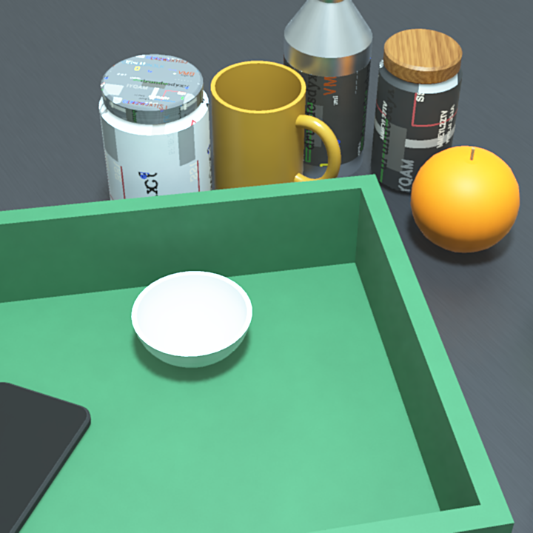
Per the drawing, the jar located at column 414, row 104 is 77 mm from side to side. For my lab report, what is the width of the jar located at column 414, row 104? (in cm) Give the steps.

Physical size = 7.7 cm, as given
So the width is 7.7 cm.
